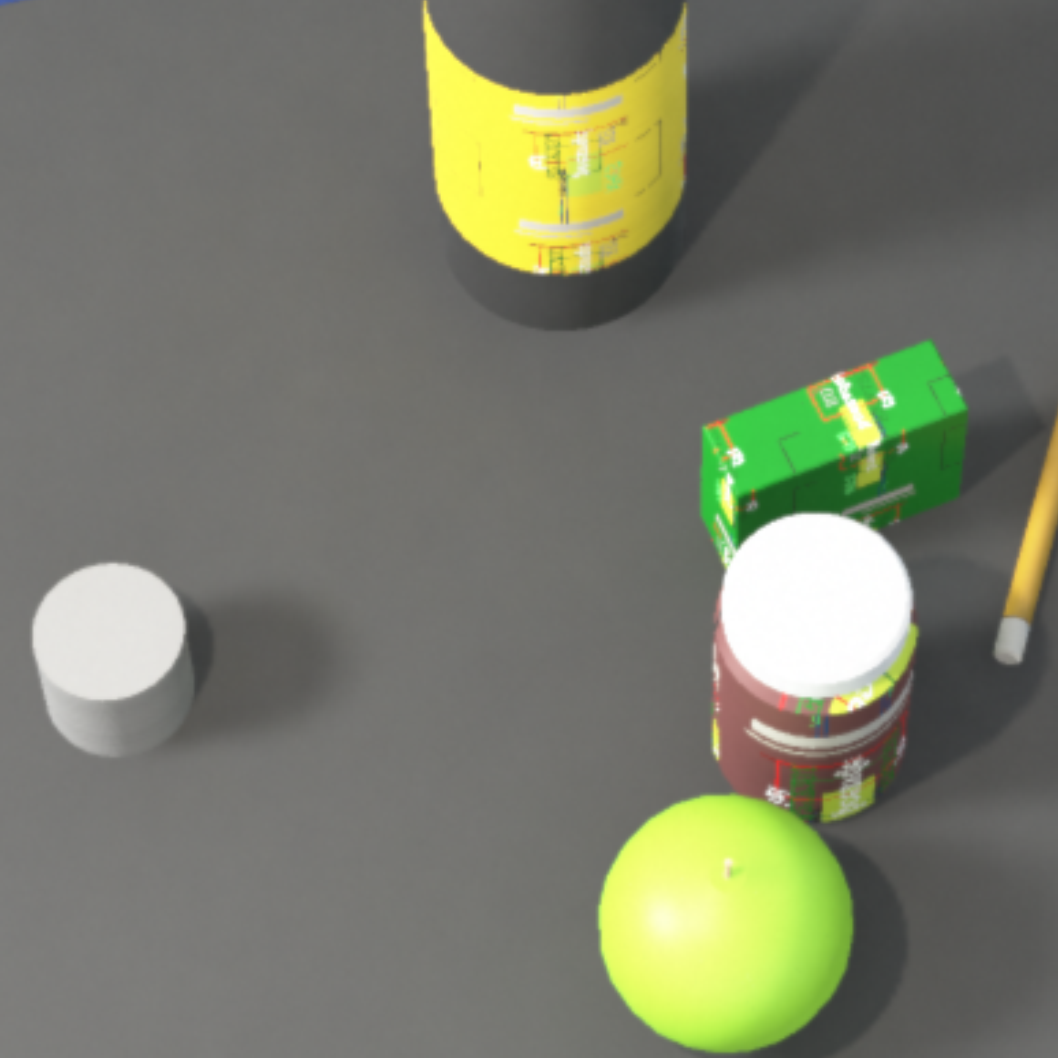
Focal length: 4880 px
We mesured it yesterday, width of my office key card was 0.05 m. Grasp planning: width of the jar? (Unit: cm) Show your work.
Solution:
Depth: about 156.3 cm
Edge pixels: (713, 665), (910, 670)
Apparent size = sqrt((910 - 713)^2 + (670 - 665)^2) = 197 px
Physical size = depth * apparent size / focal length = 156.3 * 197 / 4880 = 6.3 cm
